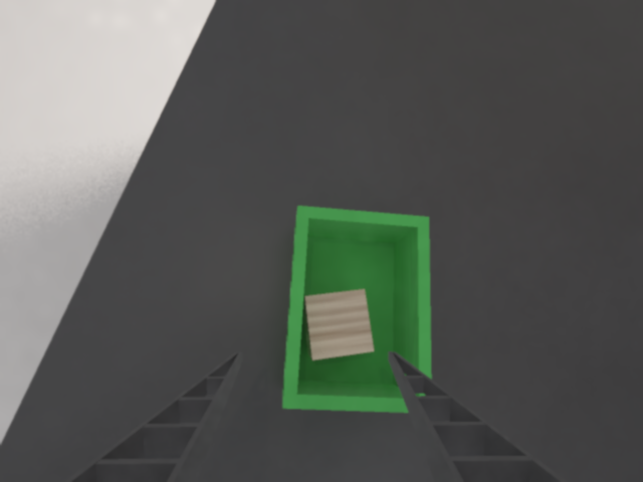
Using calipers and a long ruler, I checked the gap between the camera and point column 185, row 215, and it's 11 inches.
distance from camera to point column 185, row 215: 11 inches
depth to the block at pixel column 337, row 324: 9 inches
